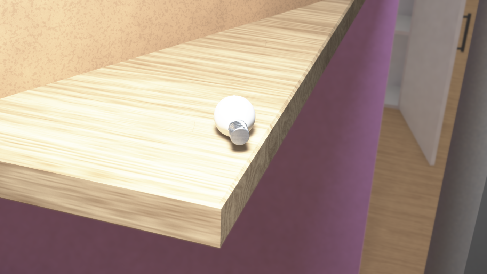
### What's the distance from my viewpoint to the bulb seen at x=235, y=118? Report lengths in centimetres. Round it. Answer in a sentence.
The camera sees the bulb seen at x=235, y=118 at a depth of 43 cm.

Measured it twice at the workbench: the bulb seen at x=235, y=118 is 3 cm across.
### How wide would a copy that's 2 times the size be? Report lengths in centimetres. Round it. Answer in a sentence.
It works out to 6 cm.

